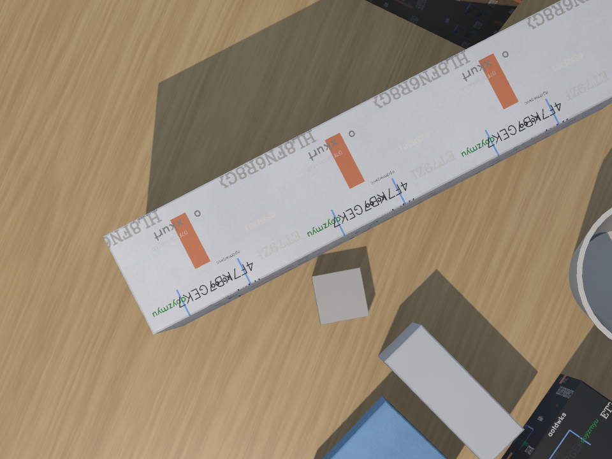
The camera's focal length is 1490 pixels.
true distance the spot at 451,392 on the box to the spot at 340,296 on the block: 9.3 cm
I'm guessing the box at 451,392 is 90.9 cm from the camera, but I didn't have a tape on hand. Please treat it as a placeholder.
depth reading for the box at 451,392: 84.5 cm
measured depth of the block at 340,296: 89.1 cm
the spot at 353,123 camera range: 74.1 cm
